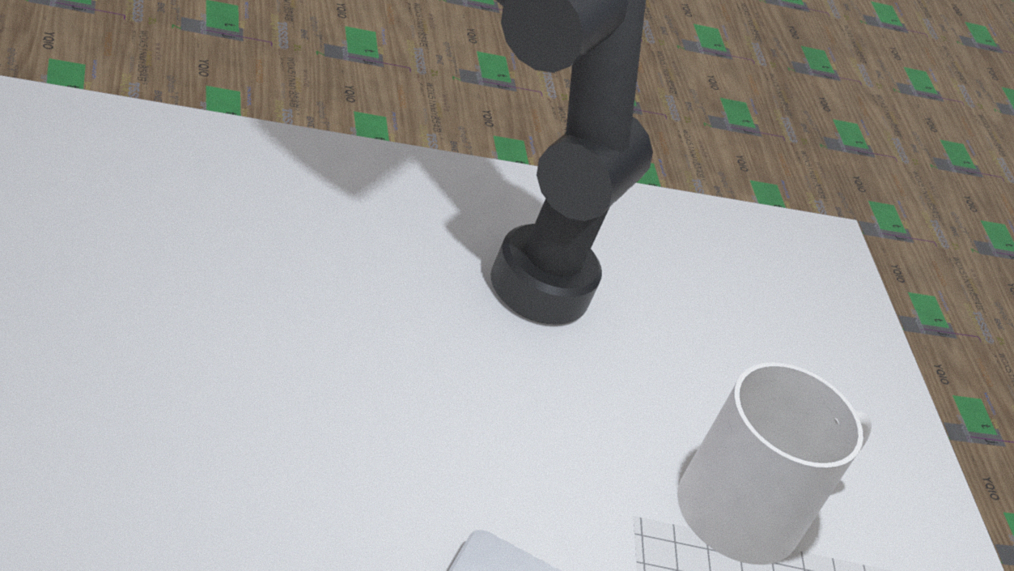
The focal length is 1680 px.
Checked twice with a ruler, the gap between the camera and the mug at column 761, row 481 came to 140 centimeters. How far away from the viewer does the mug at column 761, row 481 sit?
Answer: 140 centimeters
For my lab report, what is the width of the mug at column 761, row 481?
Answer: Around 11.5 centimeters
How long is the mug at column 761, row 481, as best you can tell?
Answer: Around 17.6 centimeters
